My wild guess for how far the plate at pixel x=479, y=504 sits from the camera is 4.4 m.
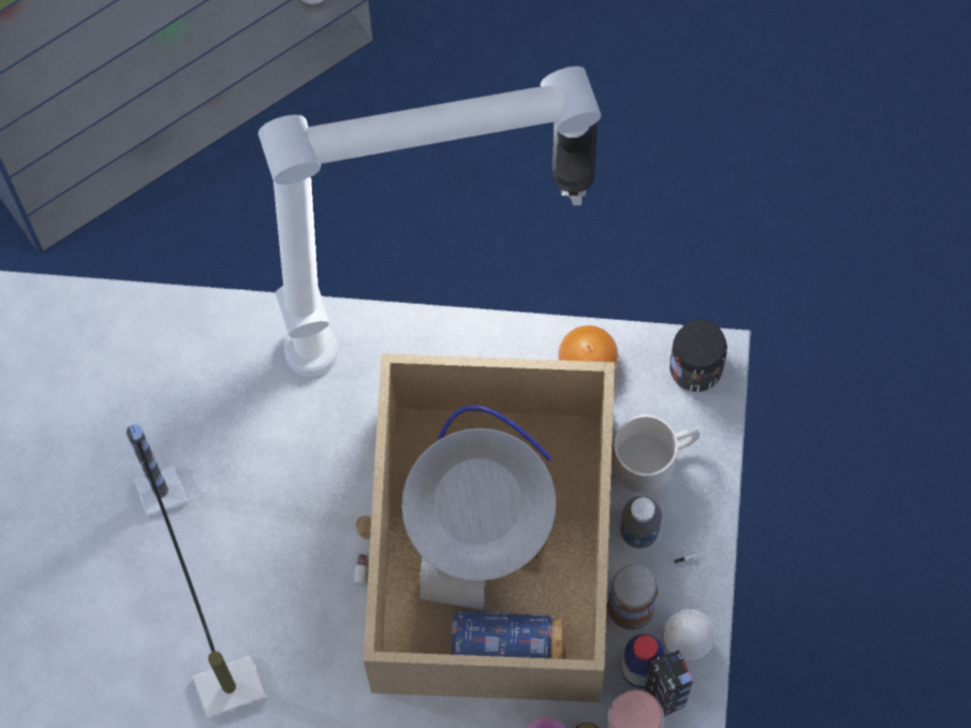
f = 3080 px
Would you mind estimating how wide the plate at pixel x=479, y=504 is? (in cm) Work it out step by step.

Distance from the camera ≈ 394.9 cm
Opposite edges: (402, 504), (555, 504)
Apparent size = 555 − 402 = 153 px
Actual size = distance from the camera × apparent size ÷ focal length = 394.9 × 153 ÷ 3080 = 19.6 cm
